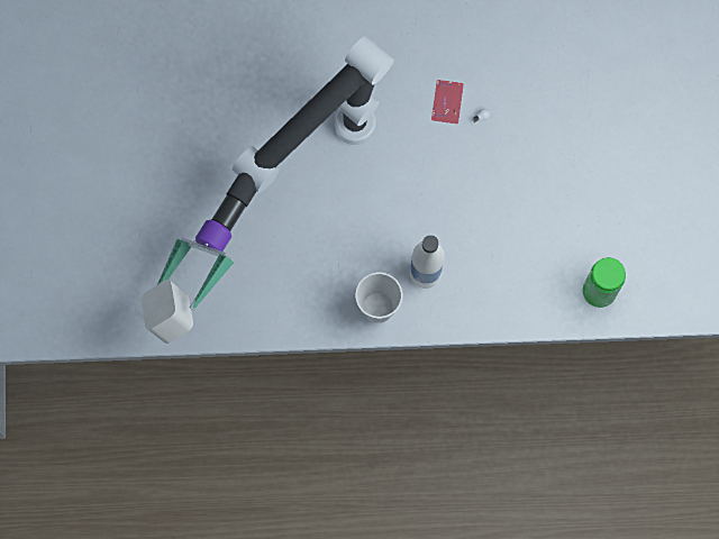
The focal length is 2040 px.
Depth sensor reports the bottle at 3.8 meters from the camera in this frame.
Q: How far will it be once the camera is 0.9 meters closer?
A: 2.9 meters
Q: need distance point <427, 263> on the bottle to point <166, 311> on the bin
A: 0.49 meters
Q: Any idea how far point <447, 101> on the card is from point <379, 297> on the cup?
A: 0.42 meters
